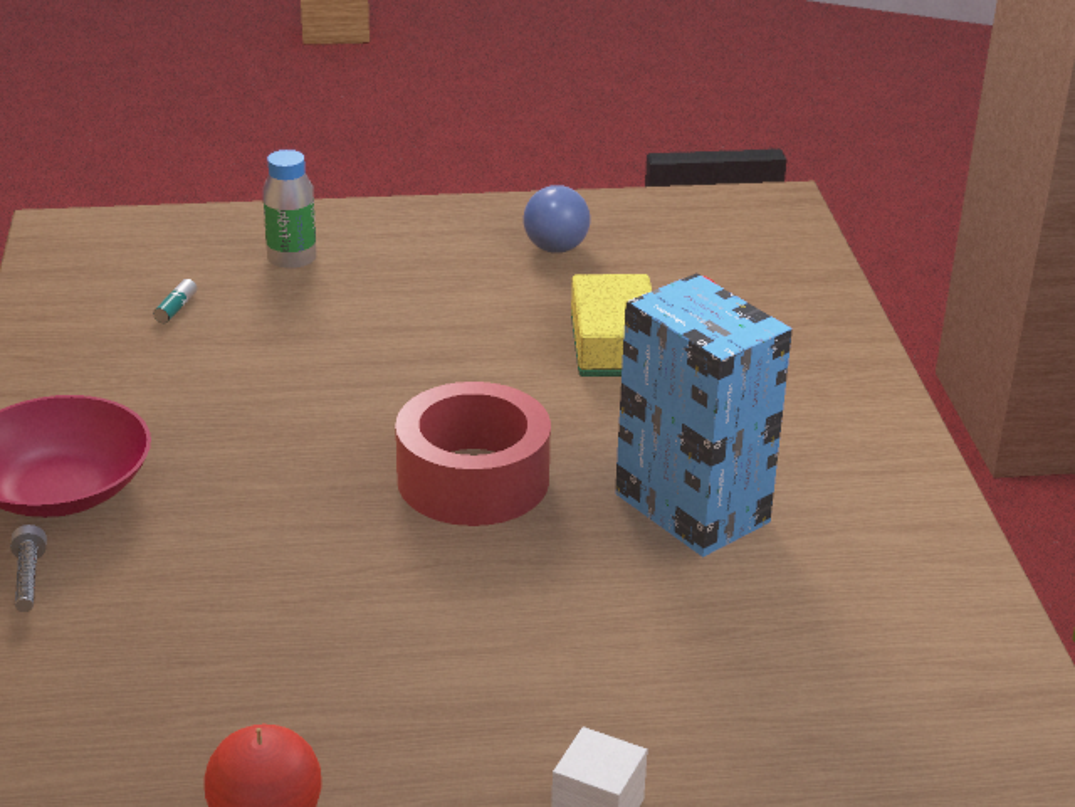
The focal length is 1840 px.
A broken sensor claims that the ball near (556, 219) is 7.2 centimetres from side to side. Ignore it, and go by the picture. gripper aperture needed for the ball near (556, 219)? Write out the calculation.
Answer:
Depth ≈ 156.0 cm
Opposite edges: (524, 219), (588, 219)
Size in pixels = 588 - 524 = 64 px
True size = depth * size in pixels / focal length = 156.0 * 64 / 1840 = 5.4 cm
